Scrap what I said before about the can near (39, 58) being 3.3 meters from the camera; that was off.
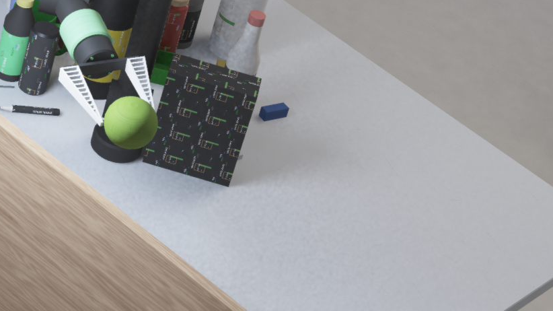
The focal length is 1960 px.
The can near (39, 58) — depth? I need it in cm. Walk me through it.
Actual span ~ 14.0 cm
Endpoints: (30, 94), (48, 21)
Apparent span = sqrt((48 - 30)**2 + (94 - 21)**2) = 75 px
Distance = focal length * actual span / apparent span = 1960 * 14.0 / 75 = 365.9 cm
